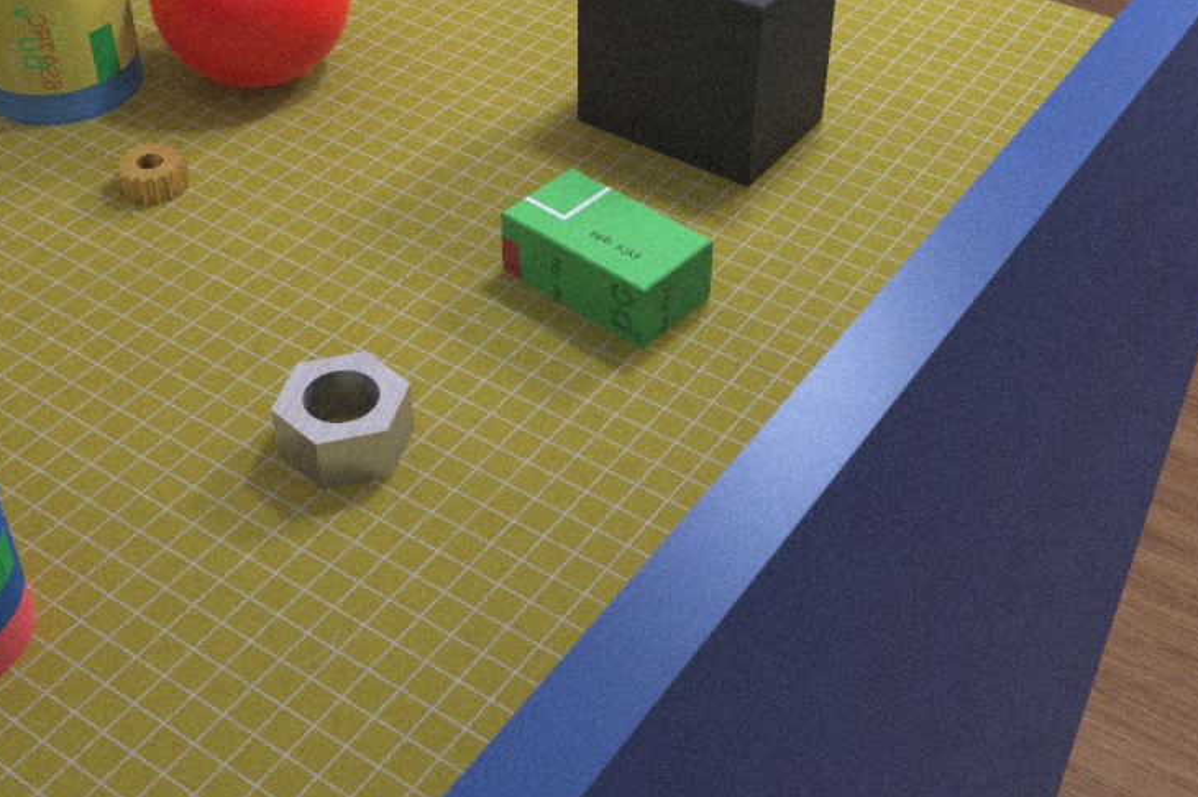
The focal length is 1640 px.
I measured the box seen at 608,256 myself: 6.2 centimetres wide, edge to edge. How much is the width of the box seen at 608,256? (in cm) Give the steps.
Actual size ≈ 6.2 cm (given)
No estimate is needed, so the answer is 6.2 cm.
